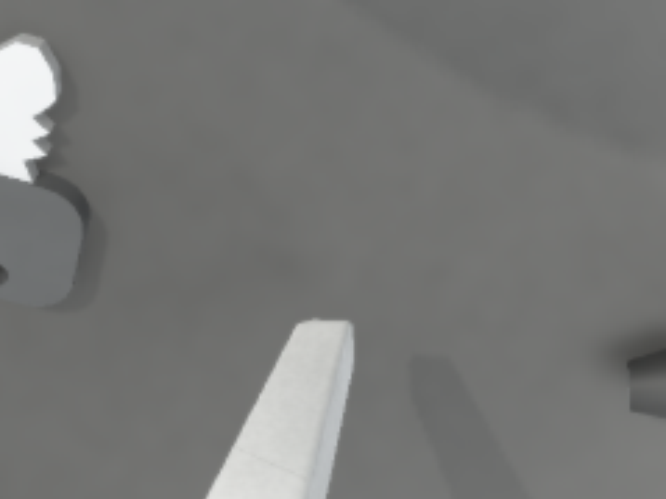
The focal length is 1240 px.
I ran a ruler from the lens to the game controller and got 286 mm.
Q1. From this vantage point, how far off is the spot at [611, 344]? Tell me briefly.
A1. Close to 171 mm.

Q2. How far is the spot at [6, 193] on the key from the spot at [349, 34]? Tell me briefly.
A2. 49 mm or so.

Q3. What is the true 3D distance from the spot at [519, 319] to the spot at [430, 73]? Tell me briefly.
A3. Somewhere around 40 mm.

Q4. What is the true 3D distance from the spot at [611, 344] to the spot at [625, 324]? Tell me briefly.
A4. Straight line: 4 mm.

